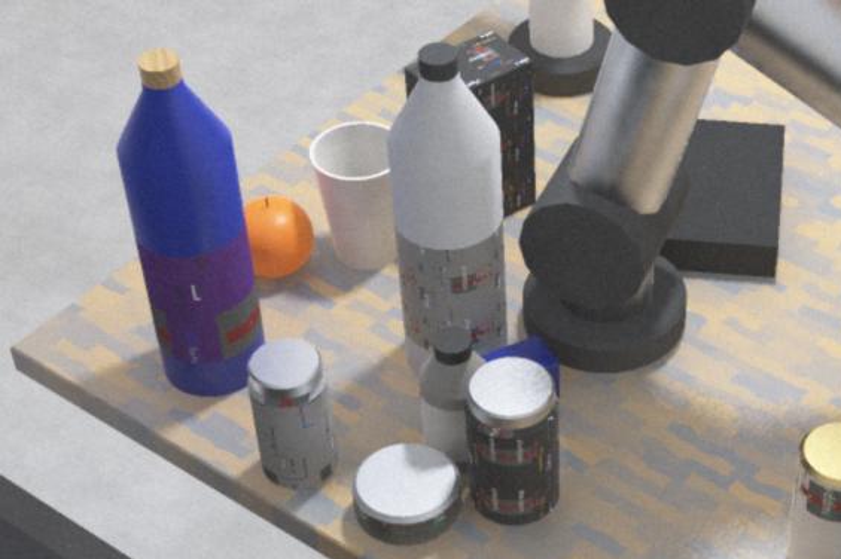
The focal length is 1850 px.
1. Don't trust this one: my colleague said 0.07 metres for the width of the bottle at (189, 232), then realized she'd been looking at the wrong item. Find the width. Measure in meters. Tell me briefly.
It's about 0.09 metres across.
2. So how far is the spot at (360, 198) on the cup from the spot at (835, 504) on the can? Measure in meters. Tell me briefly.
Roughly 0.52 metres in a straight line.
